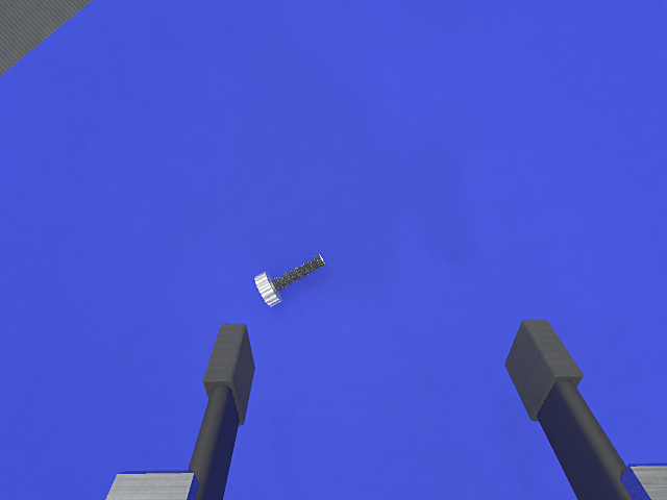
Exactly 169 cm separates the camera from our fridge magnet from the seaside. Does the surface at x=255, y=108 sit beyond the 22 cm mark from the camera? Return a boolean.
false
